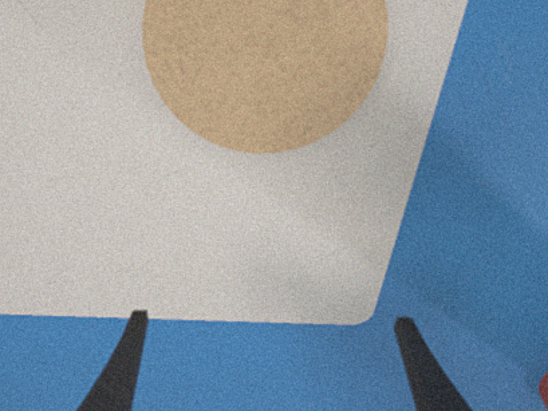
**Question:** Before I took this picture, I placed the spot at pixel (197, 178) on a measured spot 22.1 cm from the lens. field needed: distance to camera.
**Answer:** 22.1 cm

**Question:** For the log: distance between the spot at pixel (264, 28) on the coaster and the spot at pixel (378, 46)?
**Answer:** 4.4 cm

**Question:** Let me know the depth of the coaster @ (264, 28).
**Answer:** 17.4 cm

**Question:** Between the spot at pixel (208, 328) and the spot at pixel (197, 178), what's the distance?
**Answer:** 12.1 cm

